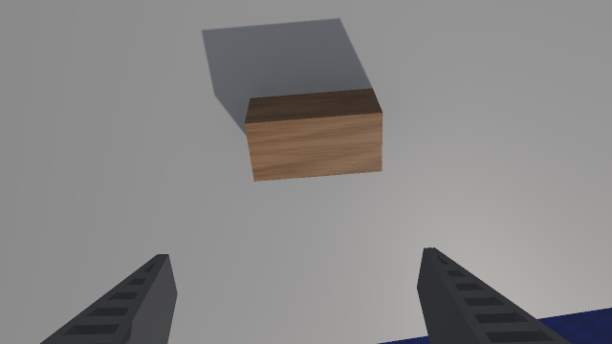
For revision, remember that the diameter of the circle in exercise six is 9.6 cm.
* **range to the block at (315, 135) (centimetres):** 16.3
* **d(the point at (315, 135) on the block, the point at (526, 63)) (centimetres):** 9.1
